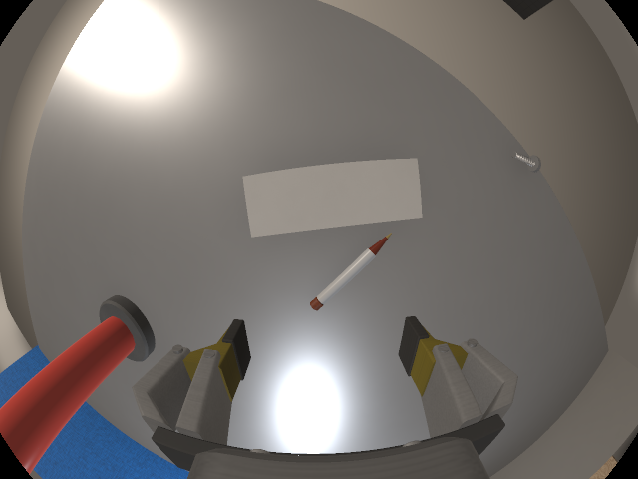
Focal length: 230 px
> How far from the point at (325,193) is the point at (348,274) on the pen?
Roughly 7.2 centimetres
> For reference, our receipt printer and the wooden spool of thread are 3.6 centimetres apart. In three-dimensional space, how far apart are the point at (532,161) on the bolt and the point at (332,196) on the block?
Roughly 22.9 centimetres
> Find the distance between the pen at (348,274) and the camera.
Roughly 19.1 centimetres
